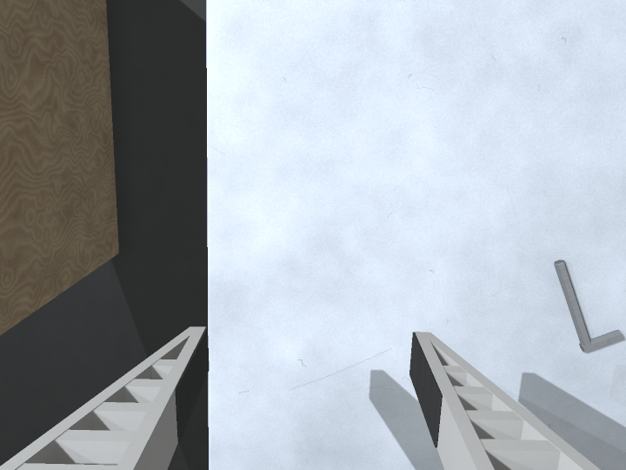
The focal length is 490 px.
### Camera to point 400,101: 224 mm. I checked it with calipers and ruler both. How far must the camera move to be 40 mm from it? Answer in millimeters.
That comes to 184 mm.

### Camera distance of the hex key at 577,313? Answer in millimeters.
242 mm from the camera.

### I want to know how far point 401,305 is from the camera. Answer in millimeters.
That's 248 mm.

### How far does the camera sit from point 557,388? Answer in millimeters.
257 mm from the camera.

